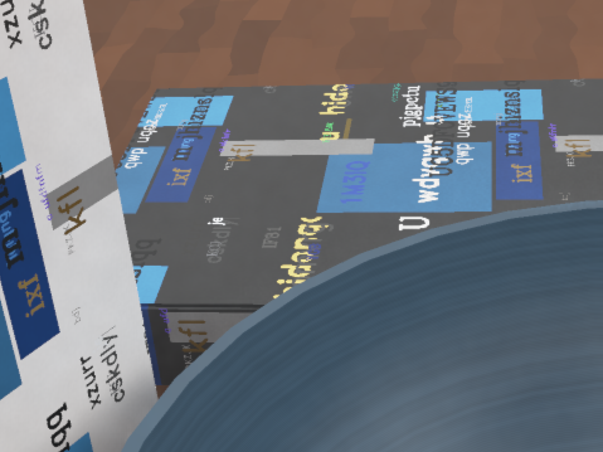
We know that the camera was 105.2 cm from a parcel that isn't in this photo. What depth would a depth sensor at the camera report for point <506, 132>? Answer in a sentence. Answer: The range from the camera to point <506, 132> is 37.8 cm.
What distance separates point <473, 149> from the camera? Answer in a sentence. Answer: In camera coordinates, point <473, 149> has a depth of 37.1 cm.
